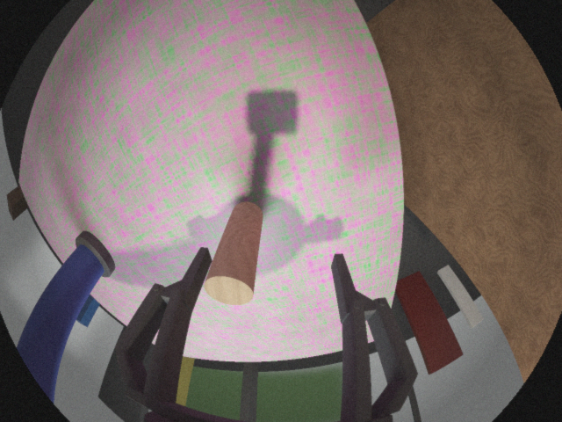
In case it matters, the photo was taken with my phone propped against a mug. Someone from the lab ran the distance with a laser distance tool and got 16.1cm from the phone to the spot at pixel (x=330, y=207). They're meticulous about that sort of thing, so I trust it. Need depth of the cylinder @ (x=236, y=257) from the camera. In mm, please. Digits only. 101
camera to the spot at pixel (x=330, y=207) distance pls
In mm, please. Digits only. 161
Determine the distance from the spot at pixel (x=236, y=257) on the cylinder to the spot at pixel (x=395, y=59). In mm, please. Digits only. 737
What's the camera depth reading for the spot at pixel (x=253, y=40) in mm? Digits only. 91
